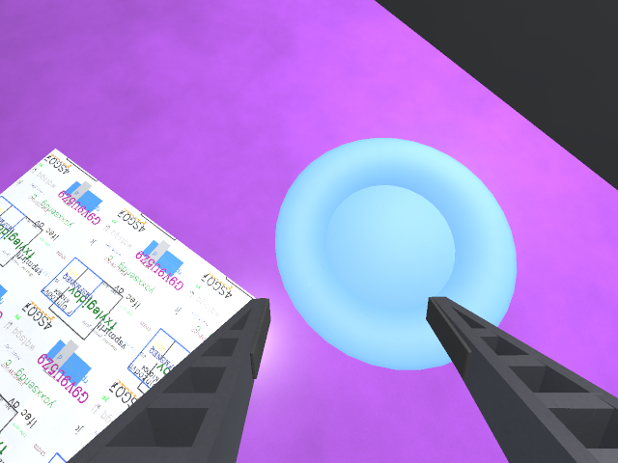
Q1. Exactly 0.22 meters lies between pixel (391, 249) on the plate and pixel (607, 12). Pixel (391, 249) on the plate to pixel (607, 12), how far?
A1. 0.22 meters

